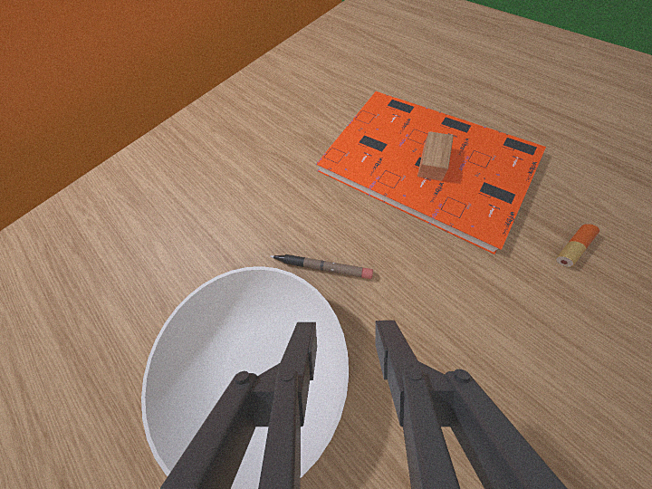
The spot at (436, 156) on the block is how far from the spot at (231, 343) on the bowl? 28.9 cm
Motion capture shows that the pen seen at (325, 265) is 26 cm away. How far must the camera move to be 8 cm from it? 18 cm
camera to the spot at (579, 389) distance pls 20.6 cm
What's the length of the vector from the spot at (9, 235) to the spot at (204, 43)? 44.3 cm
